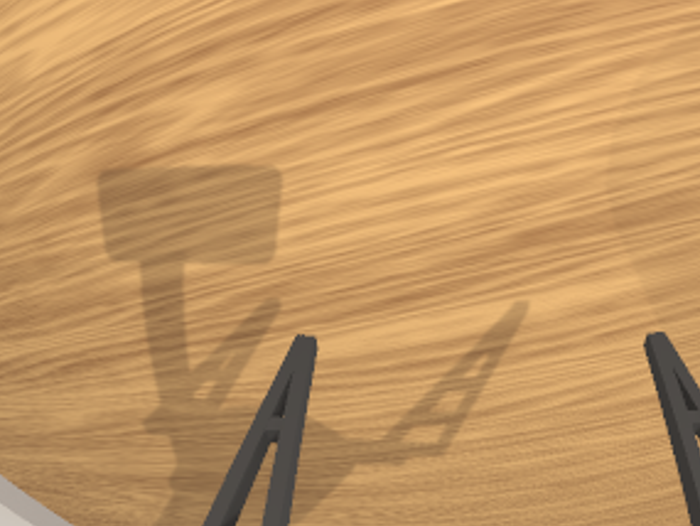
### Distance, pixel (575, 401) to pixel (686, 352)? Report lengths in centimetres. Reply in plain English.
It's about 5.3 cm.

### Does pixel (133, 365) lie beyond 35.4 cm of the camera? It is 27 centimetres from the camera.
No

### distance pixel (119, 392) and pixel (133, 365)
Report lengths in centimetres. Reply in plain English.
It comes to 3.4 cm.

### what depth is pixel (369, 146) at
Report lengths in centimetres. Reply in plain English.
Depth: 16.8 cm.

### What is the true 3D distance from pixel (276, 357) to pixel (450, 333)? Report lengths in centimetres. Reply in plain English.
I get 7.6 cm.

